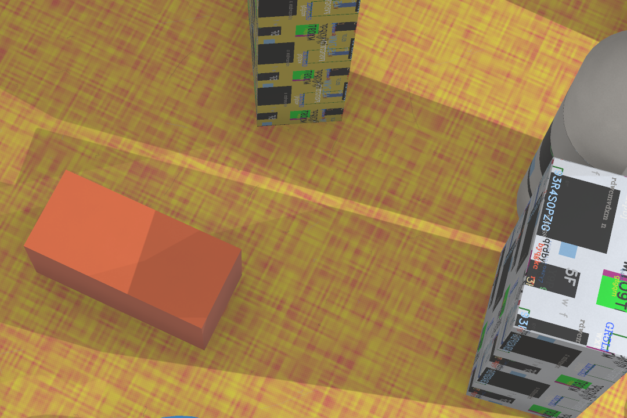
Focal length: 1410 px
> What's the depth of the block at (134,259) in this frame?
873 mm from the camera.
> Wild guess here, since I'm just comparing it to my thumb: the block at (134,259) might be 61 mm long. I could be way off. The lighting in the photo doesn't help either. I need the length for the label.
Estimated 130 mm.
